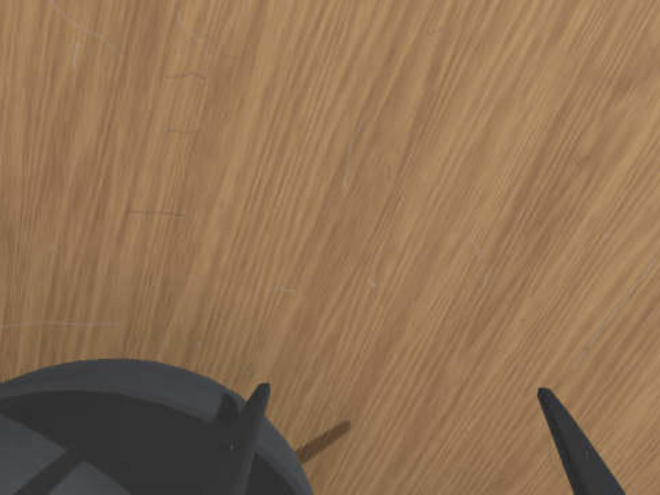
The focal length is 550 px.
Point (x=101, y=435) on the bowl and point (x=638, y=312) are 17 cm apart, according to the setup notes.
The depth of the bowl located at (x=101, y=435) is 18 cm.
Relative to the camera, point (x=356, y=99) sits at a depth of 13 cm.
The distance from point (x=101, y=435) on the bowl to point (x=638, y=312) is 17 cm.
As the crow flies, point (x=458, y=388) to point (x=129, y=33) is 13 cm.
